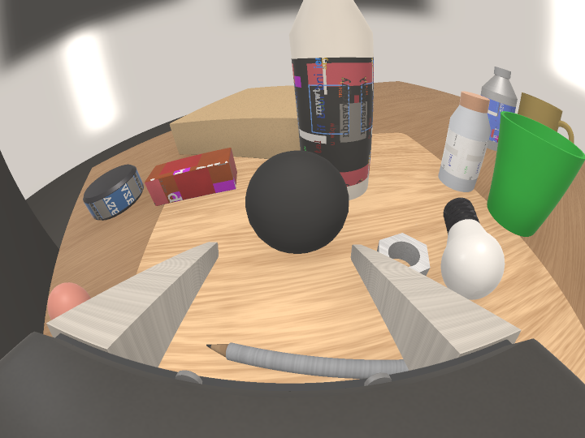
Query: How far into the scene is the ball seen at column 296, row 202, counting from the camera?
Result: 12.1 cm
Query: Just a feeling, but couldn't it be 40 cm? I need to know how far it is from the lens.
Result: 12.1 cm
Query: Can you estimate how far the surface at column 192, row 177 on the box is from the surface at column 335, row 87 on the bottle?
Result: 15.6 cm
